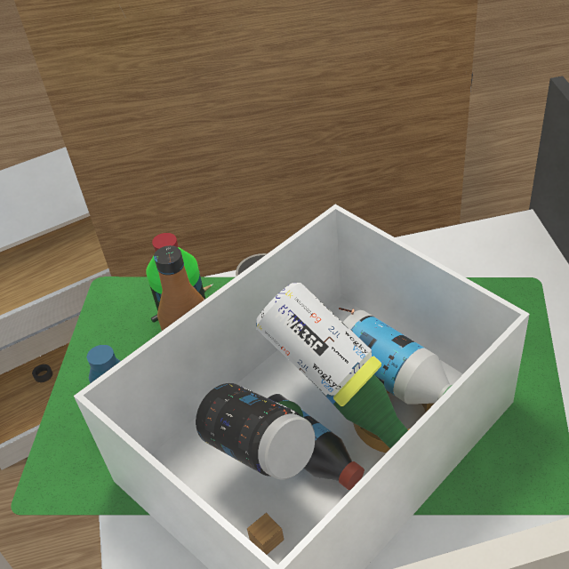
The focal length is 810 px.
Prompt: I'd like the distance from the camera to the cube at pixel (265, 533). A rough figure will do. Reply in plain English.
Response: The distance from the camera to the cube at pixel (265, 533) is 88 cm.

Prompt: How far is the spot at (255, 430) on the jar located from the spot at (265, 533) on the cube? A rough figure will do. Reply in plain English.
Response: A straight line from the spot at (255, 430) on the jar to the spot at (265, 533) on the cube would be 13 cm long.

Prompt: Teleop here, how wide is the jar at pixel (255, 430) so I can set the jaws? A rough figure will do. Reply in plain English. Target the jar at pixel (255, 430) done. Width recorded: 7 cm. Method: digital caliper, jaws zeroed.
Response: The jar at pixel (255, 430) has a width of 7 cm.

